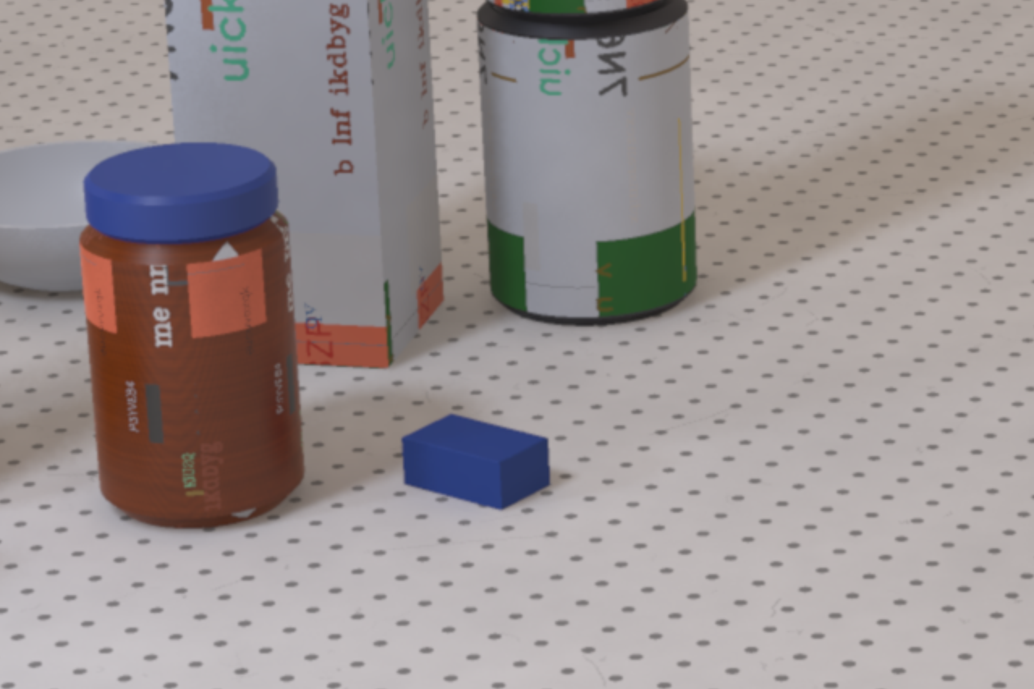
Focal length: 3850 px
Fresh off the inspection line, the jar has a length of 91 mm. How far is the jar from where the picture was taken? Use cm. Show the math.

True size = 9.1 cm, as given
Edges: (178, 142), (203, 528)
Size in pixels = √((203 - 178)² + (528 - 142)²) = 387 px
Depth = focal length · true size / size in pixels = 3850 · 9.1 / 387 = 90.5 cm
